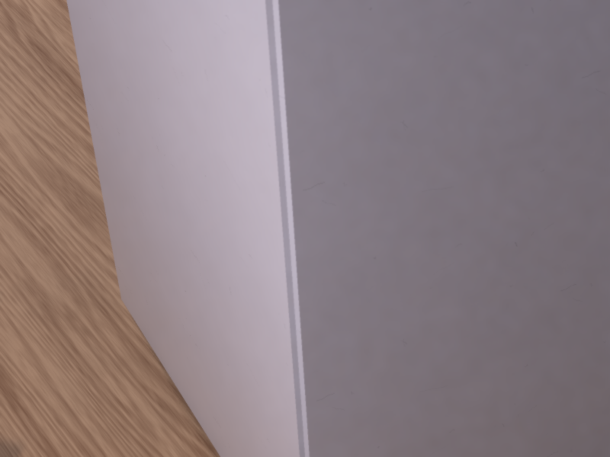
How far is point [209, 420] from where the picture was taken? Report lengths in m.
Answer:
About 1.132 m.
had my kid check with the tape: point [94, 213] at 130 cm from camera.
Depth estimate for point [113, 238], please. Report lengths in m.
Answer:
About 1.178 m.
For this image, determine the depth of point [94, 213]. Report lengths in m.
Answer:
1.3 m.
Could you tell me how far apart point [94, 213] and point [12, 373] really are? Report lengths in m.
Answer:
About 0.169 m.
